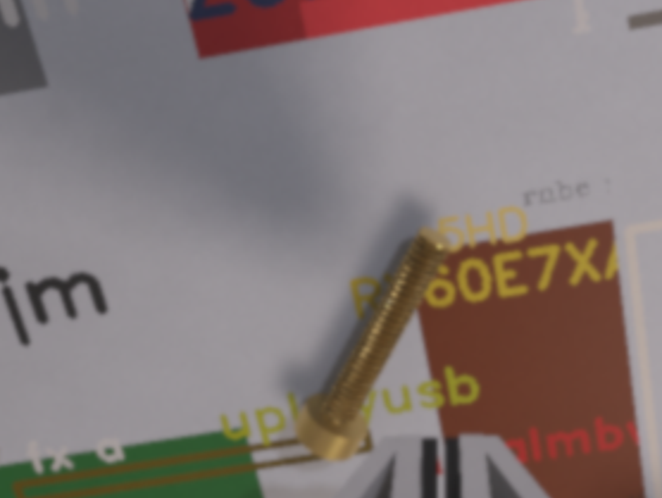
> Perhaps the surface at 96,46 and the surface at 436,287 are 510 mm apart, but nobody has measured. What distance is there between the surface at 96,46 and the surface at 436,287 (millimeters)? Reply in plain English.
A straight line from the surface at 96,46 to the surface at 436,287 would be 65 mm long.
